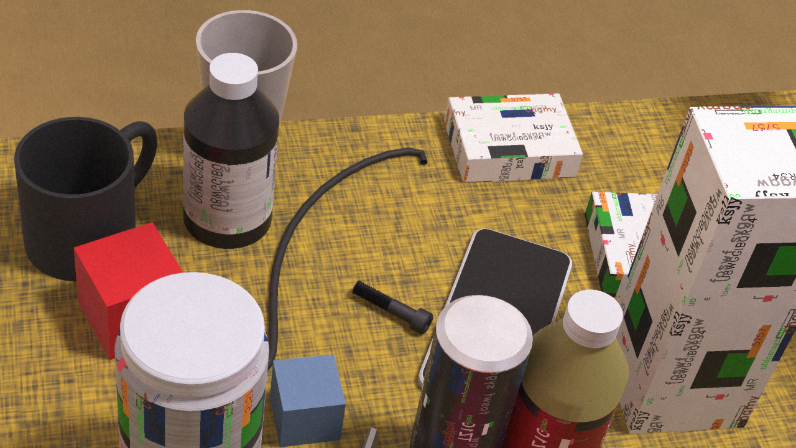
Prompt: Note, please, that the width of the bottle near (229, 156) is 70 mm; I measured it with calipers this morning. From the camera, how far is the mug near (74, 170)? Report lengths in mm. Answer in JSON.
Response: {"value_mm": 1070}

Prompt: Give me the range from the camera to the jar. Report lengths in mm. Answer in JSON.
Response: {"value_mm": 786}

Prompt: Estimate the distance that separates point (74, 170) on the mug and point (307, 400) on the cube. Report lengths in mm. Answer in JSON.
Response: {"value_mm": 283}

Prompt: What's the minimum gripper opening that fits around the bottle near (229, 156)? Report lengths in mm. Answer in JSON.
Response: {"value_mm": 70}

